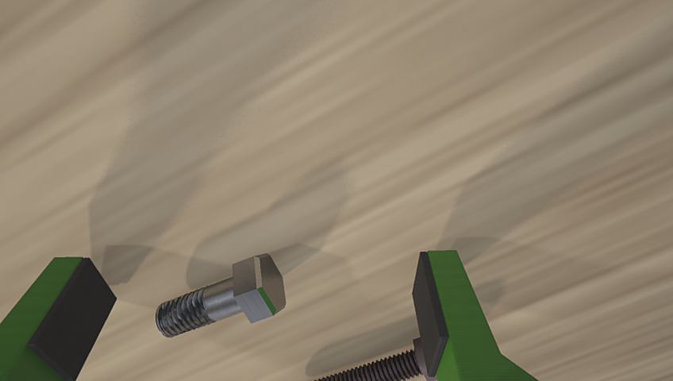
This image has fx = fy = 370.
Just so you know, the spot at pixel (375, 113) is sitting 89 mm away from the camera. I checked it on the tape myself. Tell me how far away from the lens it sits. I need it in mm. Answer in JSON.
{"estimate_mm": 89}

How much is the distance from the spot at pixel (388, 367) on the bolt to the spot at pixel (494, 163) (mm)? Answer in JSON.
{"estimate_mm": 67}

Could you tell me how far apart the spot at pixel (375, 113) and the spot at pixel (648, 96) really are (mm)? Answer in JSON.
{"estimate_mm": 65}

